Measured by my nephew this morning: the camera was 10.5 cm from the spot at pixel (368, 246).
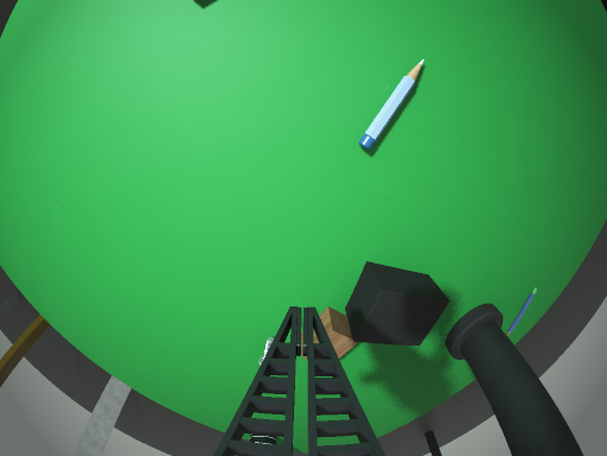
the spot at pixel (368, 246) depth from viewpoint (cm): 10.5
